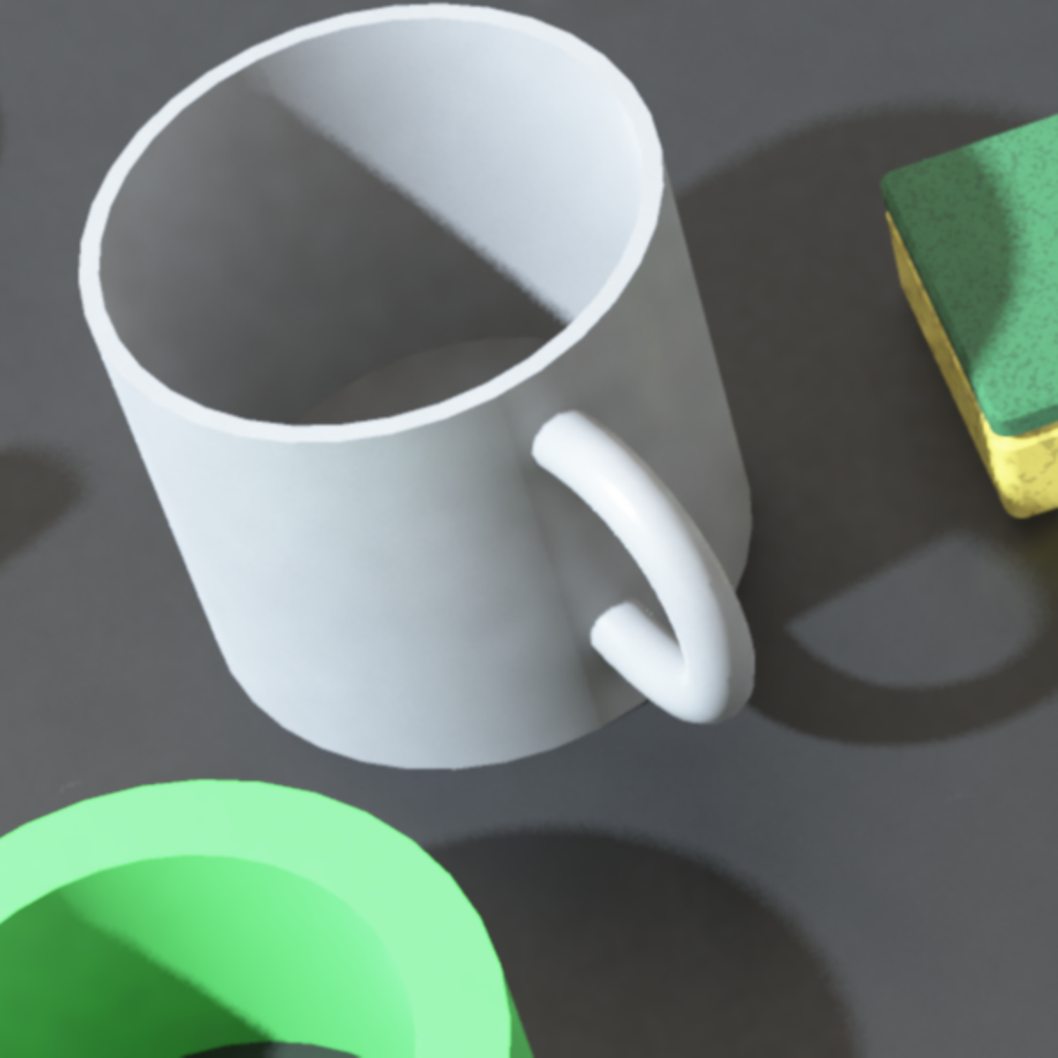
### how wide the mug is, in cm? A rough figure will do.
9 cm

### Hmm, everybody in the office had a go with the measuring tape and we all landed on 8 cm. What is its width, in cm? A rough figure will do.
8 cm

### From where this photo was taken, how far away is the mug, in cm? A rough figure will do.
70 cm

